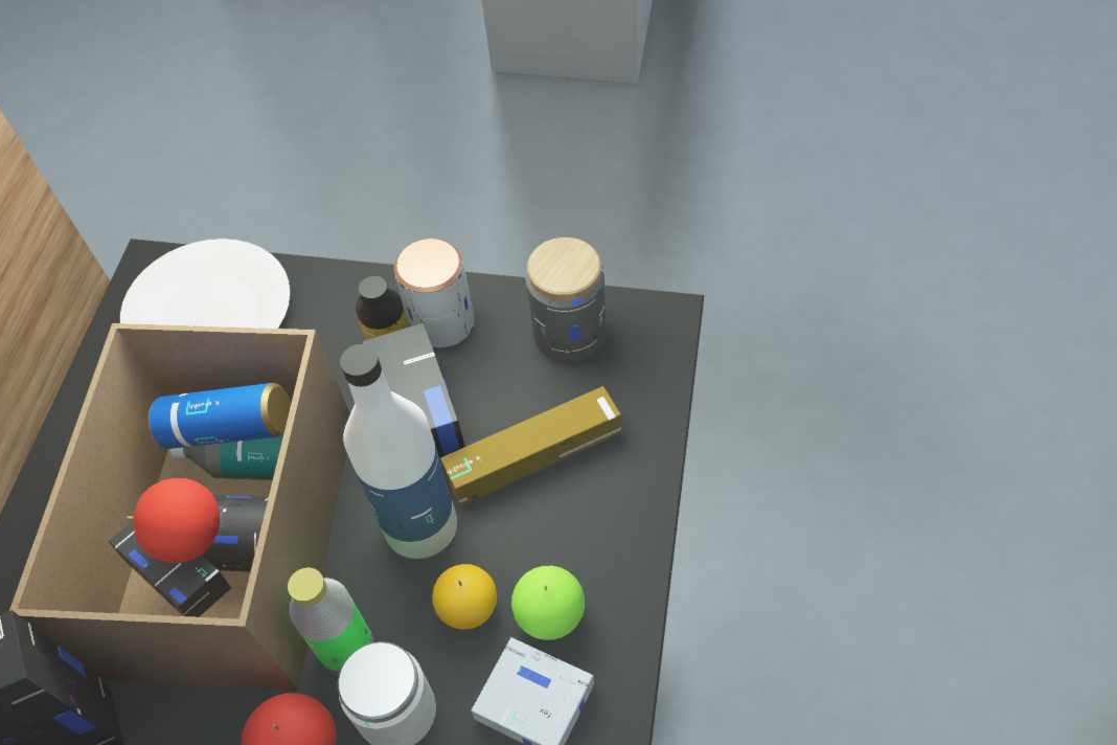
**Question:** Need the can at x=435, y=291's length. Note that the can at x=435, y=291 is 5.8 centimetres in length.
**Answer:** 5.8 centimetres end to end.

